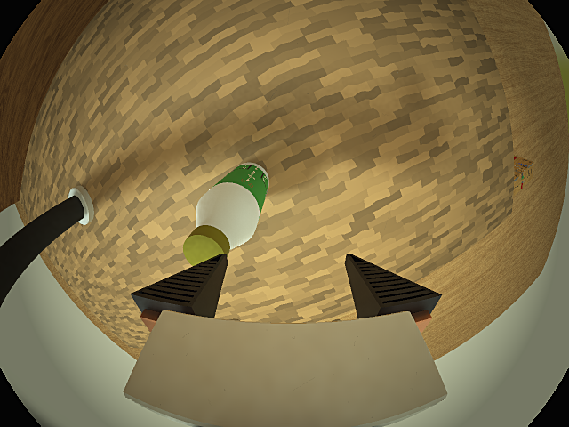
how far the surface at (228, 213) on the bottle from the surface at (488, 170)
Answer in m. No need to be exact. That's roughly 0.47 m.
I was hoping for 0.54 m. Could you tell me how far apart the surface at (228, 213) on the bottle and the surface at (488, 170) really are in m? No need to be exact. Looks like 0.47 m.
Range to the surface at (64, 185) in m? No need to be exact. It's 0.28 m away.
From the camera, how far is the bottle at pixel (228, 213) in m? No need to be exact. About 0.14 m from the camera.
